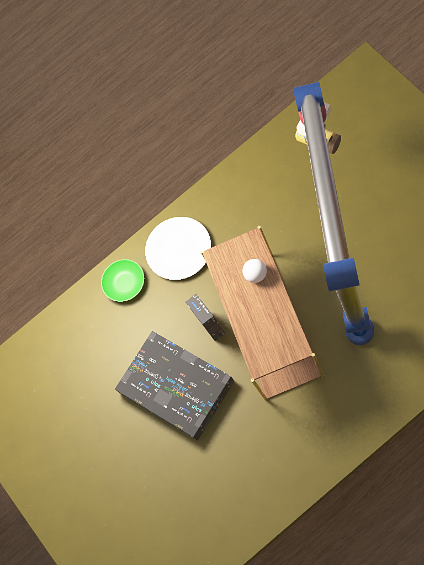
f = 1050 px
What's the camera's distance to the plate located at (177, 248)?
about 10.7 feet
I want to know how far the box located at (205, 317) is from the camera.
about 9.8 feet
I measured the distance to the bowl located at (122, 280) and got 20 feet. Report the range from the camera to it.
20 feet
